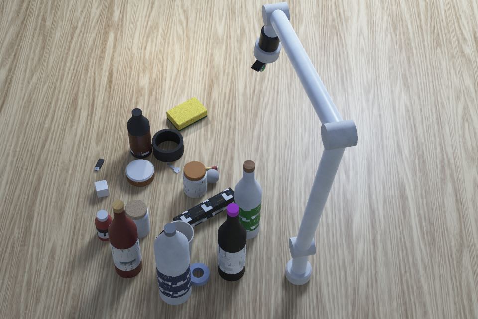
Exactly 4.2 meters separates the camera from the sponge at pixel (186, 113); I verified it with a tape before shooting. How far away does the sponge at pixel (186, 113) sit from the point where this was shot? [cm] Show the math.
Depth = 420.0 cm (given)
So the depth is 420.0 cm.
